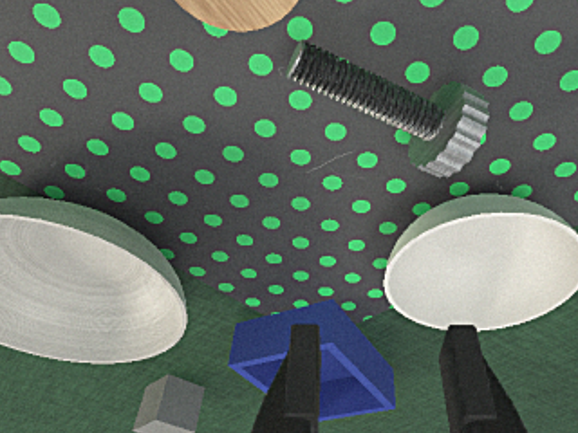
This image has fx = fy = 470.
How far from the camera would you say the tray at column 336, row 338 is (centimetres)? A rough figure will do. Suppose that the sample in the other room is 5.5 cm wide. Looks like 38 cm.
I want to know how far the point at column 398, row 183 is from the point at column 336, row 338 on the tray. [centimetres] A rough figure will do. About 15 cm, straight-line.
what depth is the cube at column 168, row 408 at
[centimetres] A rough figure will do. Maybe 51 cm.
